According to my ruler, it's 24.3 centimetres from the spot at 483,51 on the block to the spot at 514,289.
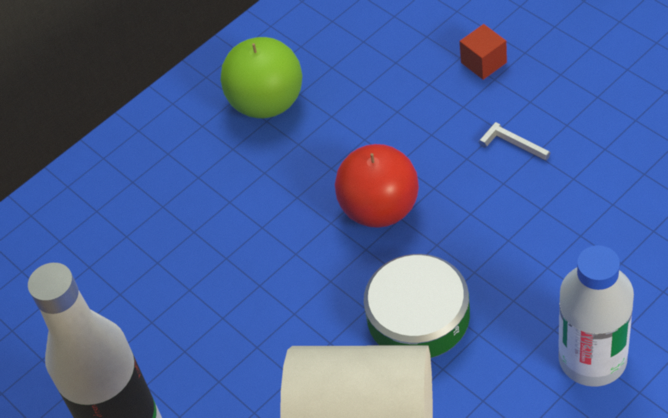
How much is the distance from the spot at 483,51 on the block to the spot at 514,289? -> 24.3 centimetres
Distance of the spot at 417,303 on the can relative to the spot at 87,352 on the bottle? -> 28.1 centimetres
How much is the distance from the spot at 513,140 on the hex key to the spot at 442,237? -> 11.7 centimetres
